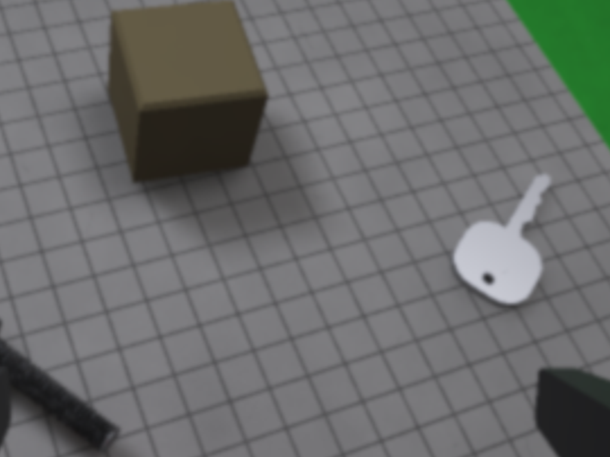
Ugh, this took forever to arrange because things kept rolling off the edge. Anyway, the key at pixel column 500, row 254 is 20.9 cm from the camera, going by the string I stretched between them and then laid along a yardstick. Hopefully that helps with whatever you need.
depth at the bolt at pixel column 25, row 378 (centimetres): 16.1
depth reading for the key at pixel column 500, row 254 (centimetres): 20.9
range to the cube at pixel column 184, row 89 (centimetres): 18
